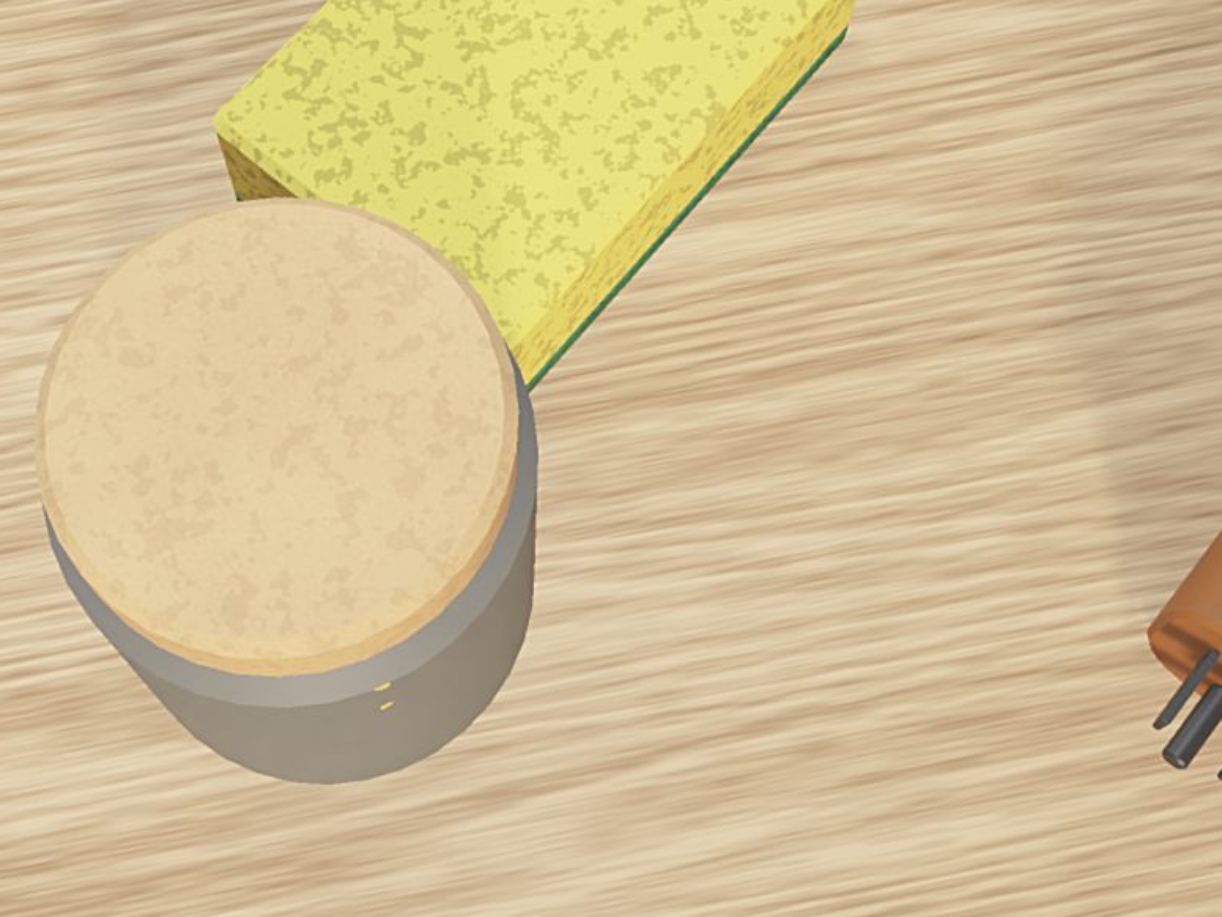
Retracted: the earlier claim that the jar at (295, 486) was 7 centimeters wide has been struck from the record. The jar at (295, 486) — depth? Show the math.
Actual size ≈ 7.1 cm
Opposite edges: (41, 490), (536, 490)
Apparent size = 536 − 41 = 495 px
Focal length ≈ 2000 px
Distance = focal length × actual size / apparent size = 2000 × 7.1 / 495 = 28.7 cm
